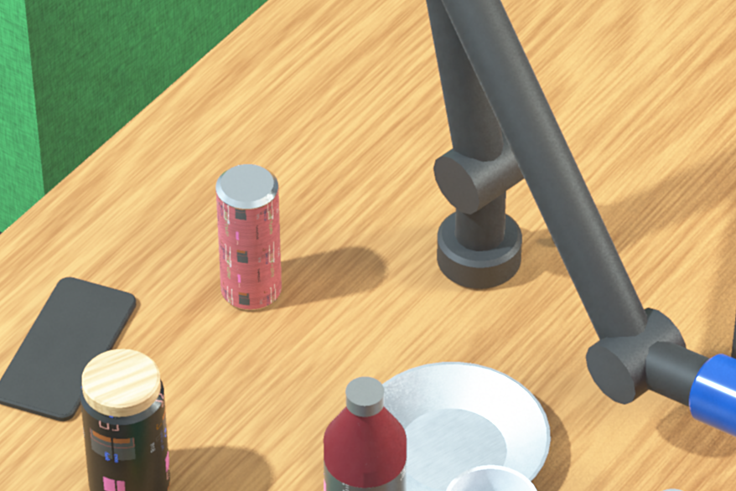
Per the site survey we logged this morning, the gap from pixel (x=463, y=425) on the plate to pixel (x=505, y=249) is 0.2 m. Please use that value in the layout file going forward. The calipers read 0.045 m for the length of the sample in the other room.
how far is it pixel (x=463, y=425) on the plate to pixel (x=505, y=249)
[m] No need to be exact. 0.2 m
